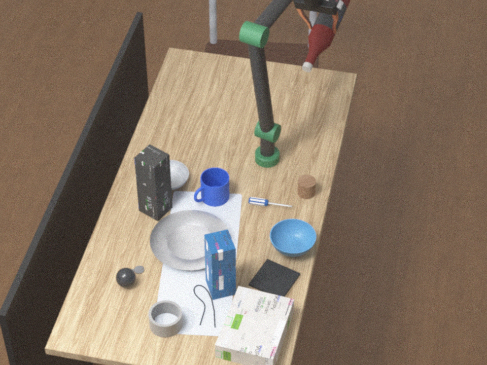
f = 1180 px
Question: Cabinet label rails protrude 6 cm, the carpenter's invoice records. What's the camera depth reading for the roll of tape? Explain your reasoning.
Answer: Physical span ≈ 9.0 cm
Edges: (148, 318), (182, 318)
Span in pixels = 182 - 148 = 34 px
Depth = focal length * physical span / span in pixels = 1180 * 9.0 / 34 = 312.4 cm
